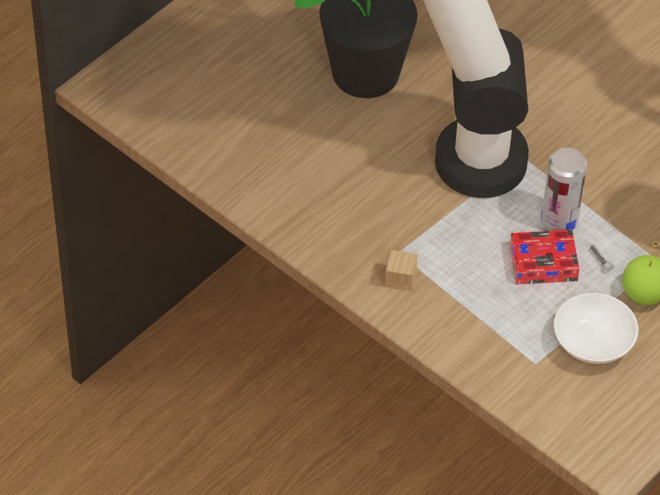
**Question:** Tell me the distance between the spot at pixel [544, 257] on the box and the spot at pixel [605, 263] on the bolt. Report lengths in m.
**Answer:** About 0.09 m.

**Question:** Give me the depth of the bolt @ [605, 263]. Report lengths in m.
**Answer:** About 3.54 m.

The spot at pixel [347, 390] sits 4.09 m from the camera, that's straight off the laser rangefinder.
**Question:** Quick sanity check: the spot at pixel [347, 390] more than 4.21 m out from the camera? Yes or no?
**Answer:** No.

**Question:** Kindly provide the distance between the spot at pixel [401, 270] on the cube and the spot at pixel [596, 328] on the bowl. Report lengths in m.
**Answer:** About 0.26 m.

